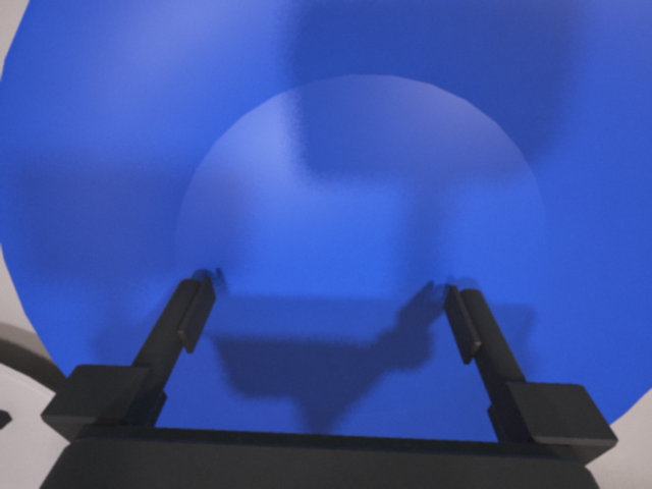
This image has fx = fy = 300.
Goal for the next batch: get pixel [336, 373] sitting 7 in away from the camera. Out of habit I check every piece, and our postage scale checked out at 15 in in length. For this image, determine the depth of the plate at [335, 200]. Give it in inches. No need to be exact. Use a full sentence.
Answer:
Along the camera's viewing axis, the plate at [335, 200] is 5 in out.
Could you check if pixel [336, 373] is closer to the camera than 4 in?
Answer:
No.
